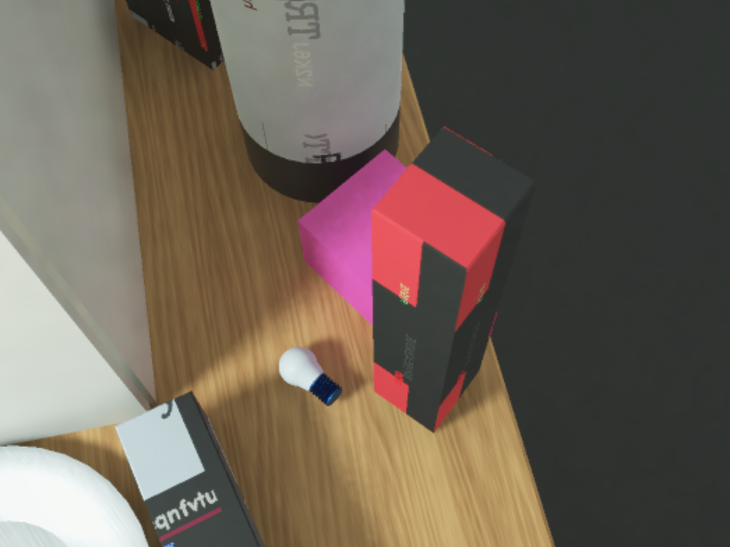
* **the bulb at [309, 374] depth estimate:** 42.4 cm
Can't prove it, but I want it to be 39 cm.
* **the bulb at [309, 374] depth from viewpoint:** 42.4 cm
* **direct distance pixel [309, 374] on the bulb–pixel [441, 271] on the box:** 16.4 cm
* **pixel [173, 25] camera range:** 51.5 cm
